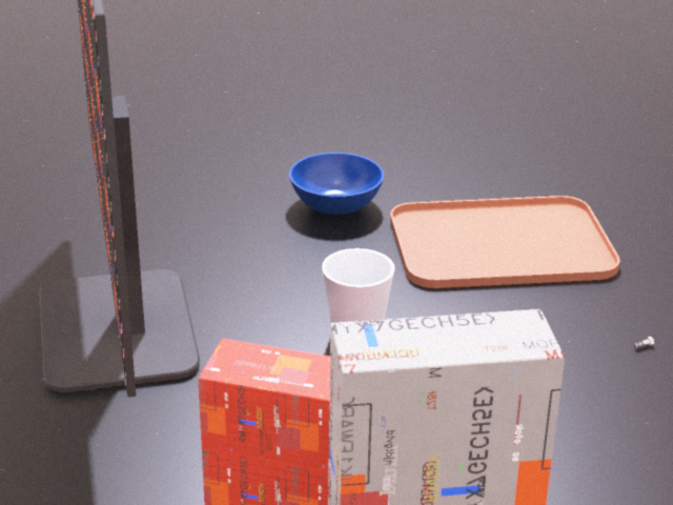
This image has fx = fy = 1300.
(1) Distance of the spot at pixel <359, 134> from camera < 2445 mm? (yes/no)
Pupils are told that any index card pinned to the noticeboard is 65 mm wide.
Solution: Yes
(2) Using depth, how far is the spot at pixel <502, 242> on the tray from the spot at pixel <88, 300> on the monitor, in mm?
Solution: 531 mm
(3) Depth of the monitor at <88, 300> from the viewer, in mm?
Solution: 1530 mm
